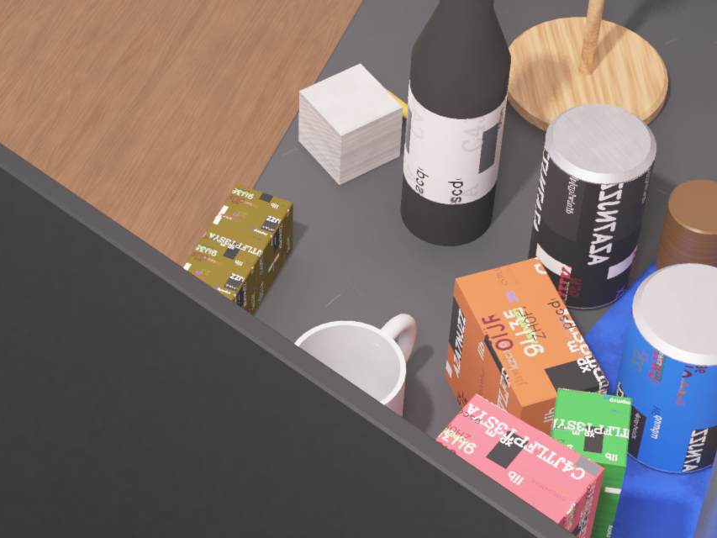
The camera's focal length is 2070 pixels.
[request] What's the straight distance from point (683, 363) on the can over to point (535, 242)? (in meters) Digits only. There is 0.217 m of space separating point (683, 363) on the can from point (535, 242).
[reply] 0.217
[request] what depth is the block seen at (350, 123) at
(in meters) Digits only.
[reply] 1.651
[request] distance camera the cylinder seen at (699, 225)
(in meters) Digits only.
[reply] 1.57
